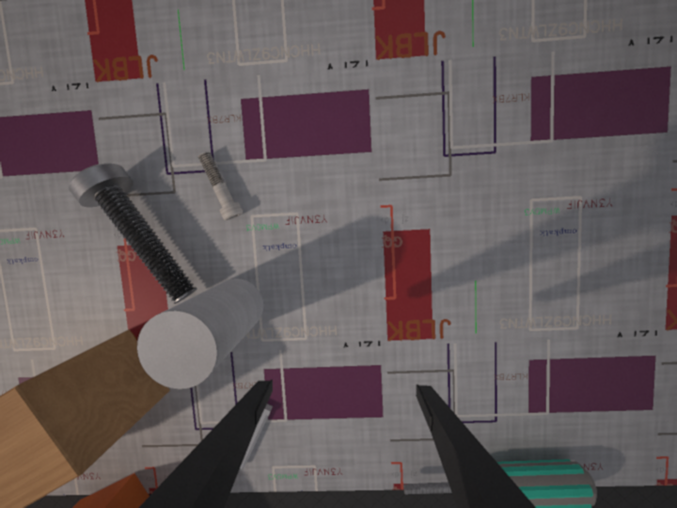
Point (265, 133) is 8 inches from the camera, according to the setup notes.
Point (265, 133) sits 8 inches from the camera.
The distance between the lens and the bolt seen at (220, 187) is 8 inches.
